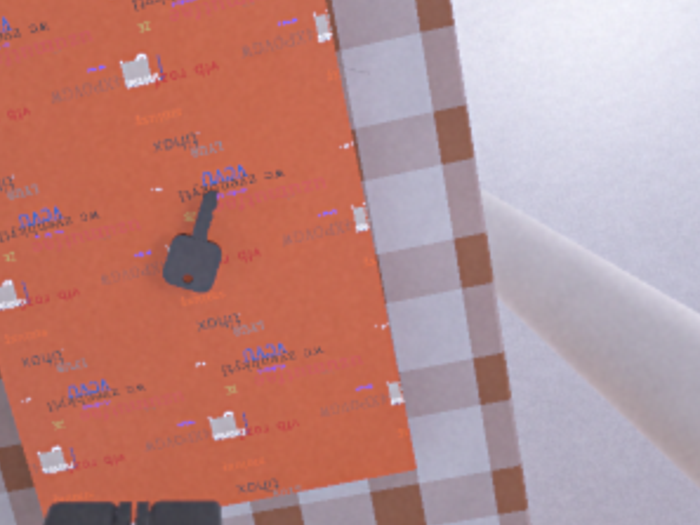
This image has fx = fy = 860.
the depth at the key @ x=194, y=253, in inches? Approx. 12.9 in.
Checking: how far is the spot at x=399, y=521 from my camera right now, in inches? Approx. 15.4 in.
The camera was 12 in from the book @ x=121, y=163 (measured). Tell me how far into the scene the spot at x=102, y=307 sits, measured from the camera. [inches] Approx. 12.5 in.
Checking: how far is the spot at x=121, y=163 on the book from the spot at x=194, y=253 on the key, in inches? Approx. 1.7 in.
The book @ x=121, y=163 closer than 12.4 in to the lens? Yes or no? Yes.
